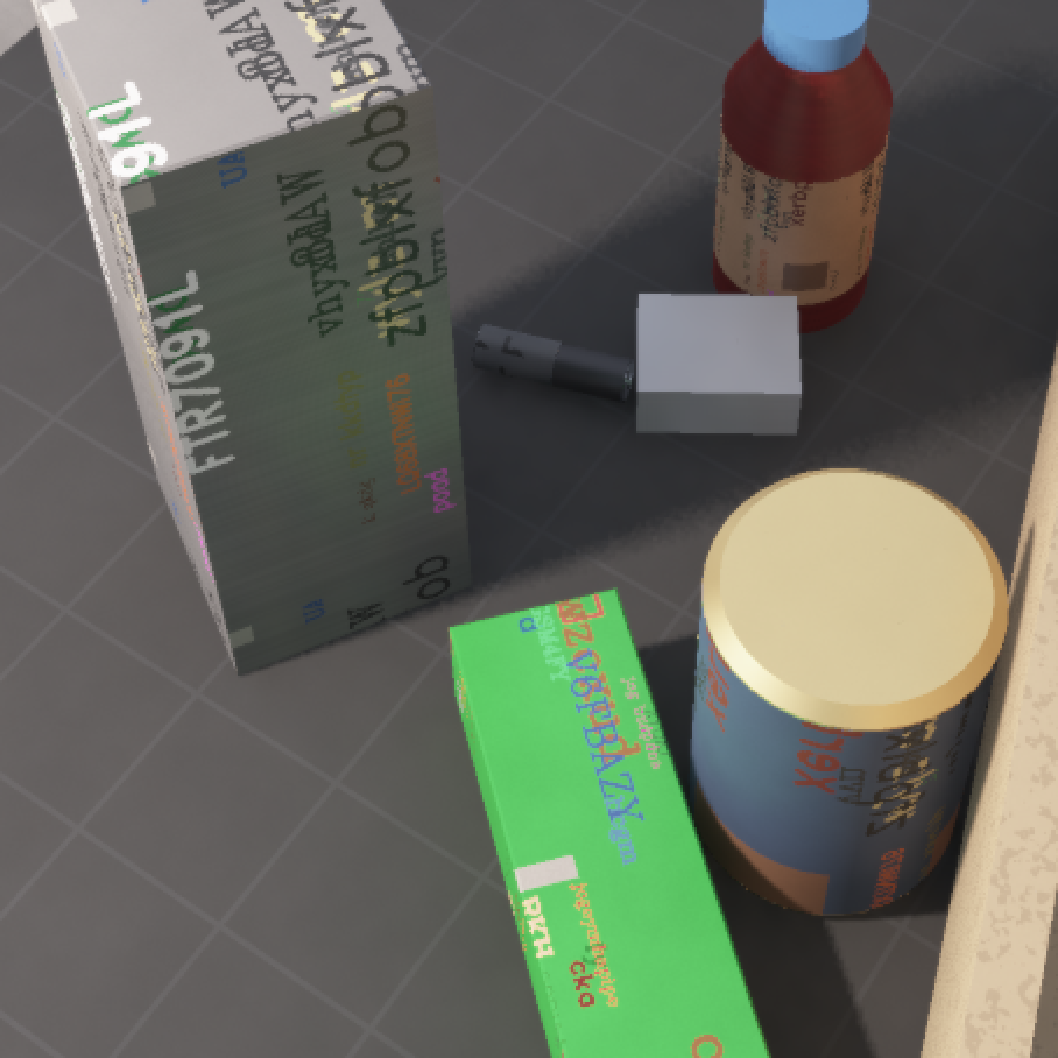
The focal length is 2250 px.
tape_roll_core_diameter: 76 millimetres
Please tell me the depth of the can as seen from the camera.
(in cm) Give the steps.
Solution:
Actual size ≈ 7.0 cm
Edges: (698, 653), (979, 729)
Size in pixels = √((979 - 698)² + (729 - 653)²) = 291 px
Distance = focal length · actual size / size in pixels = 2250 · 7.0 / 291 = 54.1 cm
